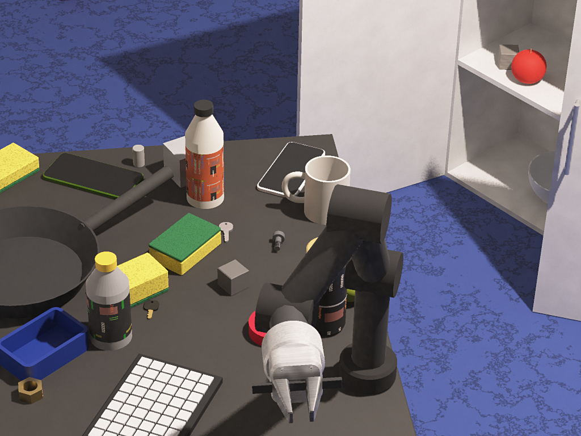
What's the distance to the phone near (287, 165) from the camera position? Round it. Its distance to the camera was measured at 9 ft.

No need to estimate: it's 9 ft.

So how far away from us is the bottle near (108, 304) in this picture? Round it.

8 ft.

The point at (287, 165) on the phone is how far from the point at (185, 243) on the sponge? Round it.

It comes to 1 ft.

